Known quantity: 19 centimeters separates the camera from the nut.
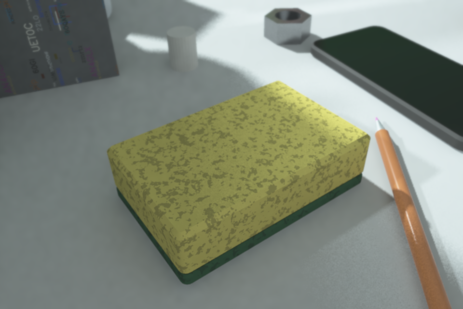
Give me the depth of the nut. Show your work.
Distance from the camera ≈ 19.0 cm, as given
No estimate is needed, so the answer is 19.0 cm.
